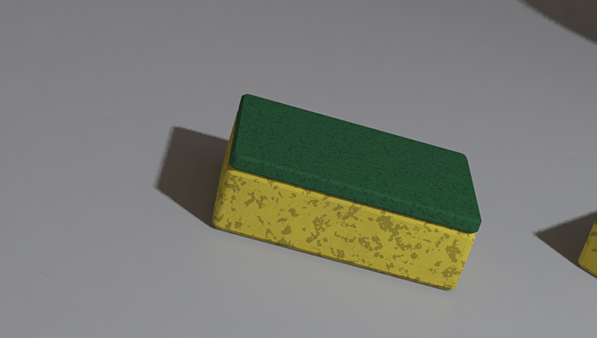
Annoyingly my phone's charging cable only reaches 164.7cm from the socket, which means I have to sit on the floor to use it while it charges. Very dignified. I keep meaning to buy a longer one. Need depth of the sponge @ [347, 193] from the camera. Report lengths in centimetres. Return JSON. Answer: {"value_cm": 47.5}
